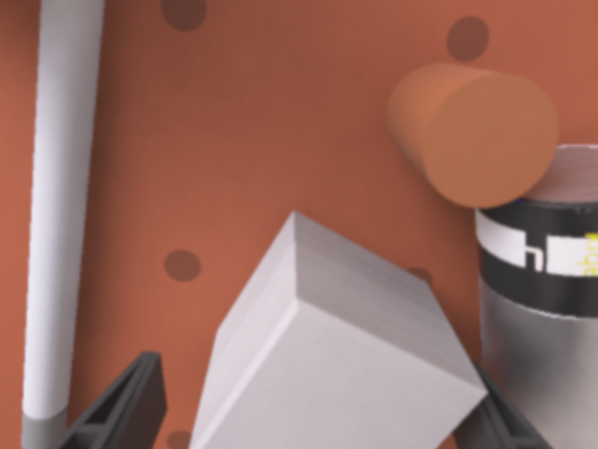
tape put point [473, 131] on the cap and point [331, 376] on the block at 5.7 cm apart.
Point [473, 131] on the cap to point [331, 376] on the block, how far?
5.7 cm
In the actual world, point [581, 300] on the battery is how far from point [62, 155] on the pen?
12.5 cm
